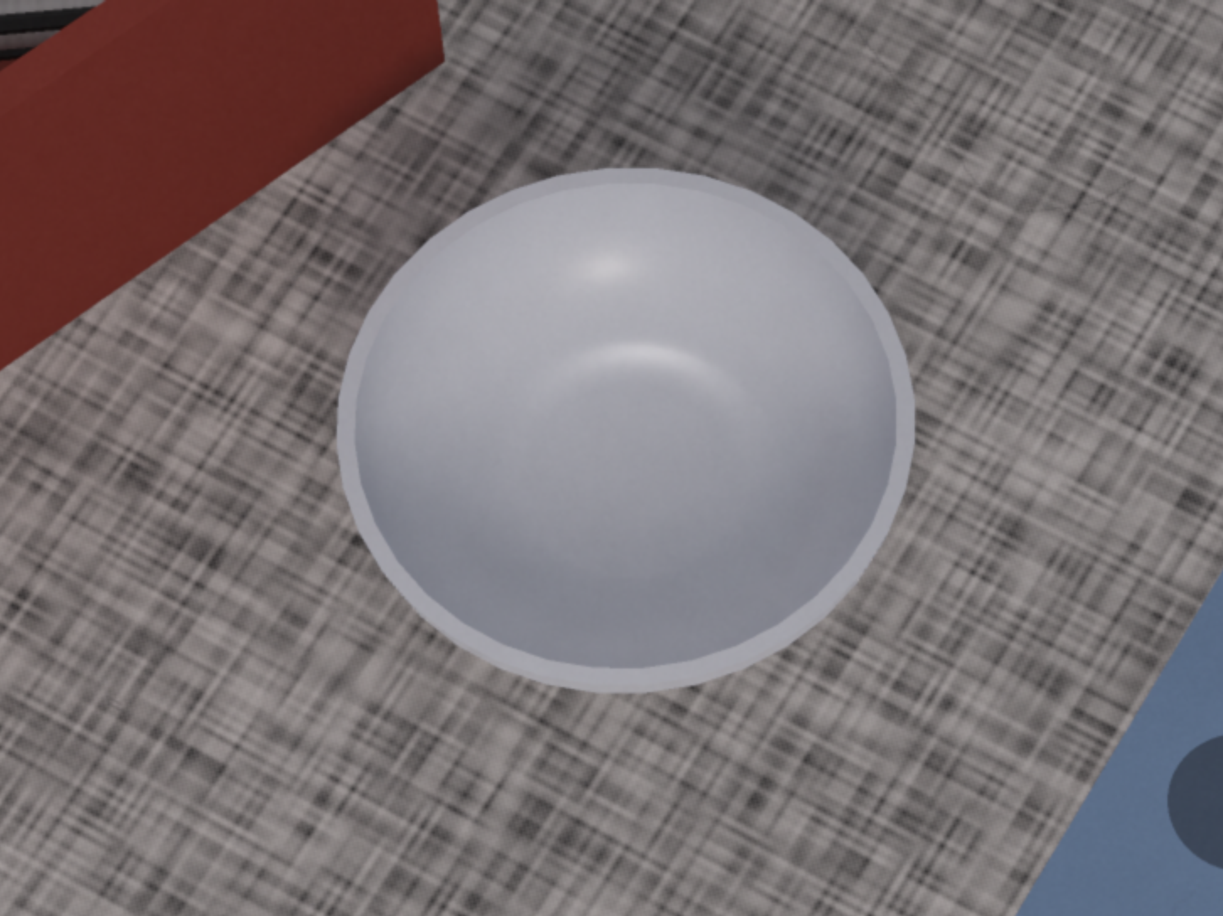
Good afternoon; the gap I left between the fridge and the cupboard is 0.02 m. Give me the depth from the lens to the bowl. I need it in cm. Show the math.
True size ≈ 9.6 cm
Edge pixels: (337, 430), (913, 430)
Size in pixels = 913 - 337 = 576 px
Focal length ≈ 5660 px
Depth = focal length * true size / size in pixels = 5660 * 9.6 / 576 = 94.3 cm
